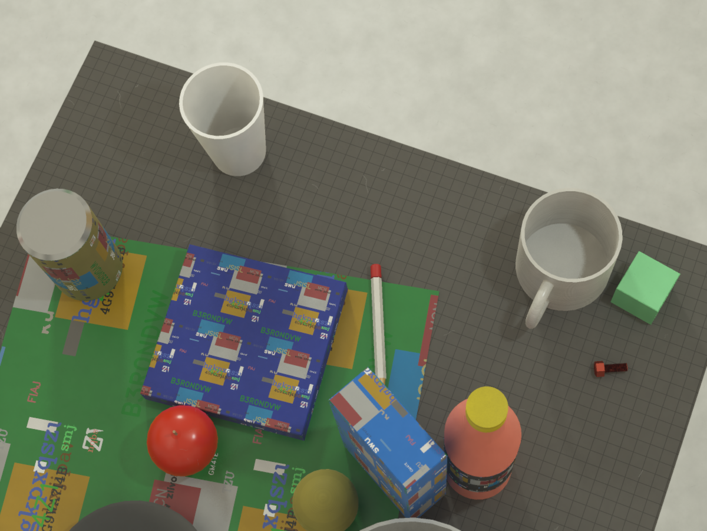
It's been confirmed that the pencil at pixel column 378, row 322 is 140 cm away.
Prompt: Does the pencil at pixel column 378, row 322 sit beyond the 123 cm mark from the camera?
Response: Yes

